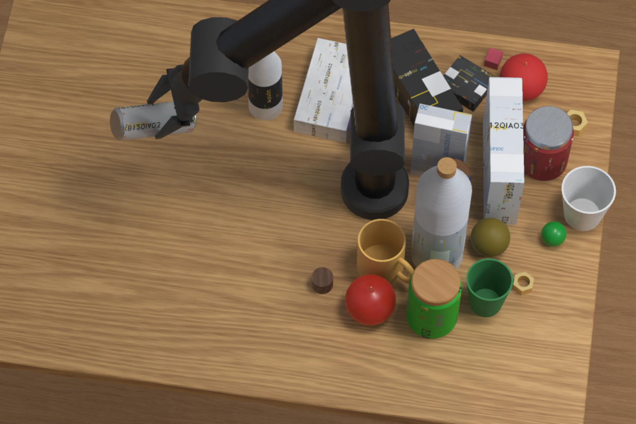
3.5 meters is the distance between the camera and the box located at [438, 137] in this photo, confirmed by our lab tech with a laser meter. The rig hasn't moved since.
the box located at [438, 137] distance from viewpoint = 3.5 meters.
